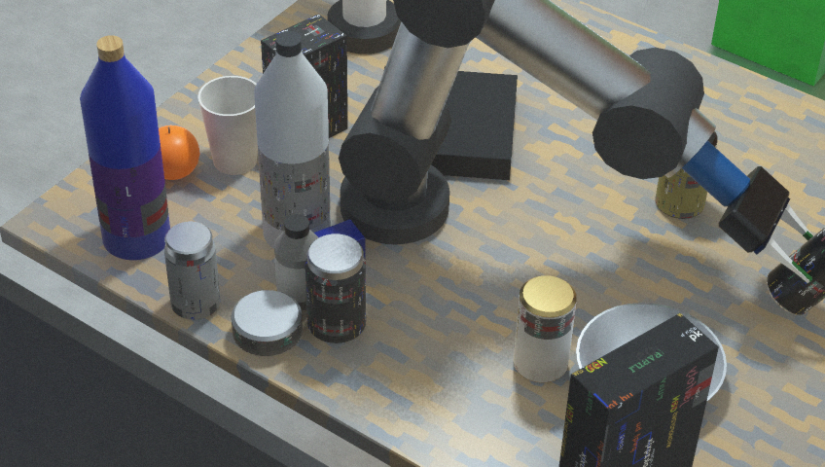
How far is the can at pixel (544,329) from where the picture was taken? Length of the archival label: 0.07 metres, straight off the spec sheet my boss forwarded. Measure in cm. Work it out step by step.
Actual size ~ 13.1 cm
Edges: (537, 382), (550, 276)
Size in the image = sqrt((550 - 537)**2 + (382 - 276)**2) = 107 px
Focal length ~ 1610 px
Depth = focal length * actual size / size in the image = 1610 * 13.1 / 107 = 197.1 cm
